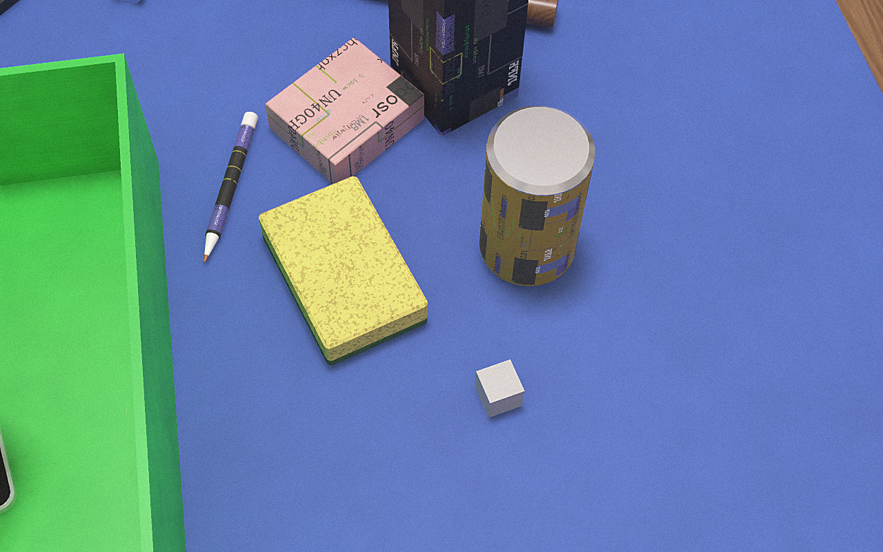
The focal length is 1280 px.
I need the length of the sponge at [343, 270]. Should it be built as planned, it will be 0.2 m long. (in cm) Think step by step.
Depth ≈ 84.7 cm
Edge pixels: (307, 195), (382, 342)
Apparent size = sqrt((382 - 307)^2 + (342 - 195)^2) = 165 px
Real size = depth * apparent size / focal length = 84.7 * 165 / 1280 = 10.9 cm
